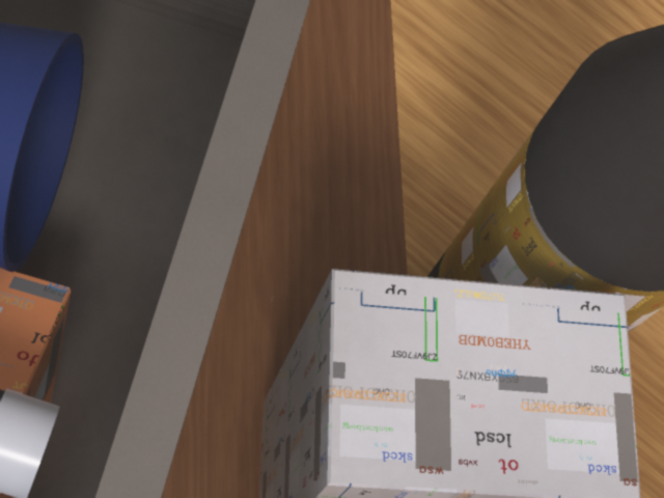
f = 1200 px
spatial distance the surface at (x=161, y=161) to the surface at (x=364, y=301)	205 mm
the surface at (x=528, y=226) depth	401 mm
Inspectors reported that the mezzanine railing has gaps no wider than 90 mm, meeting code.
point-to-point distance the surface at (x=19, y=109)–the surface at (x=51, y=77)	73 mm
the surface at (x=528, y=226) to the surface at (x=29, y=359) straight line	175 mm
